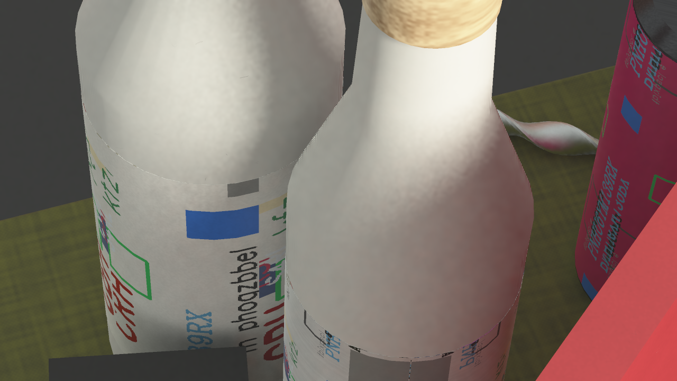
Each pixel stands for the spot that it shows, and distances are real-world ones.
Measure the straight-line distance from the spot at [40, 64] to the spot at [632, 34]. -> 124 centimetres.
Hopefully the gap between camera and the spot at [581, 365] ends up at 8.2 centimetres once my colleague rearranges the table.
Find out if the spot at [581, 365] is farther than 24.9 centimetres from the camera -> Yes.
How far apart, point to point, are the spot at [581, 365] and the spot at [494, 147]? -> 10.1 centimetres.
